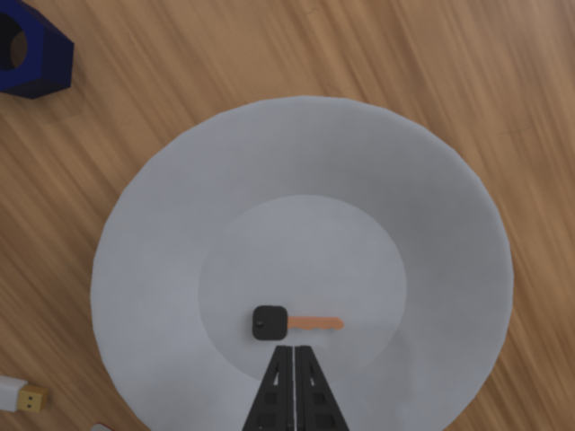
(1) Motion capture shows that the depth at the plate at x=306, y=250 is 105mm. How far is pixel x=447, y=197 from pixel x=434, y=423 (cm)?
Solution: The 3D distance between pixel x=447, y=197 and pixel x=434, y=423 comes to 8.5 cm.
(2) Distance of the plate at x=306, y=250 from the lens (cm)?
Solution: In camera coordinates, the plate at x=306, y=250 has a depth of 10.5 cm.
